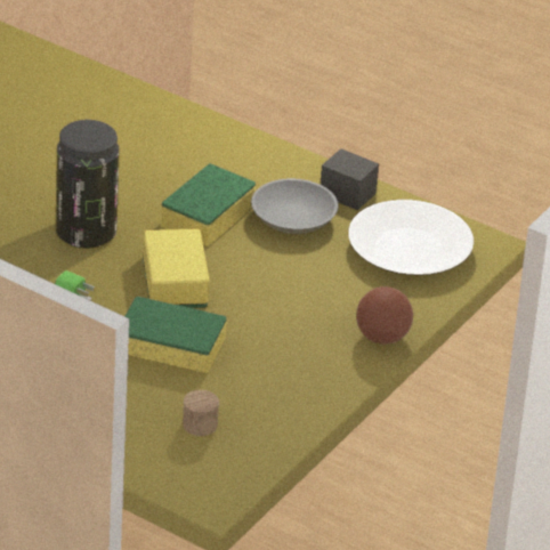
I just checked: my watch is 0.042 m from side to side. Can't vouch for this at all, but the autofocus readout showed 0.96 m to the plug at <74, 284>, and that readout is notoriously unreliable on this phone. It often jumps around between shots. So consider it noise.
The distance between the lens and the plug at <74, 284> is 3.37 m.
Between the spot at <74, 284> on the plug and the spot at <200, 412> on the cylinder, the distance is 0.28 m.
